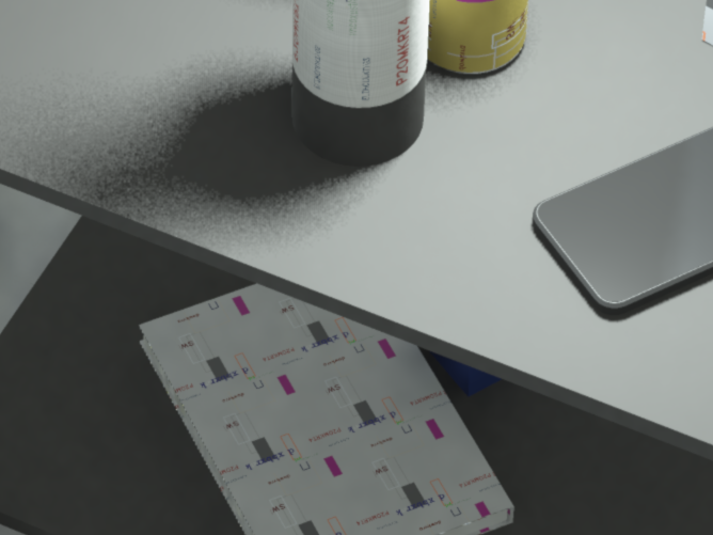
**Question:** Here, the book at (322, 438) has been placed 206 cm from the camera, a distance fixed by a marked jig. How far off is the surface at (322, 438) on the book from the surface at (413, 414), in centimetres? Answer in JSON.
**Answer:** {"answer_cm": 5}

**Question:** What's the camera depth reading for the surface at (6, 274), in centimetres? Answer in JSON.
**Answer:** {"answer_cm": 215}

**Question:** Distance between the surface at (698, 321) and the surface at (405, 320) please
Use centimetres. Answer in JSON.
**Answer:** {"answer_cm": 13}

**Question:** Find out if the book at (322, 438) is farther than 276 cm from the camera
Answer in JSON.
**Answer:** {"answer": false}

